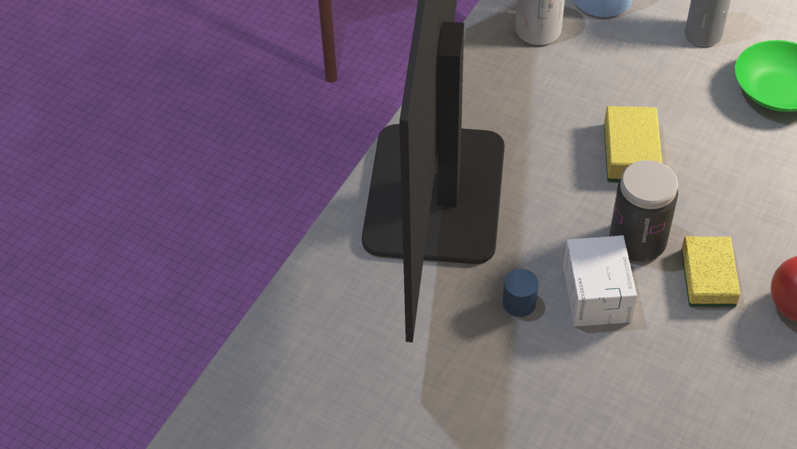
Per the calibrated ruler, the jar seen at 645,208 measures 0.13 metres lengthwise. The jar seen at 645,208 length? 0.13 metres
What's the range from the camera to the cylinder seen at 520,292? 1.57 metres
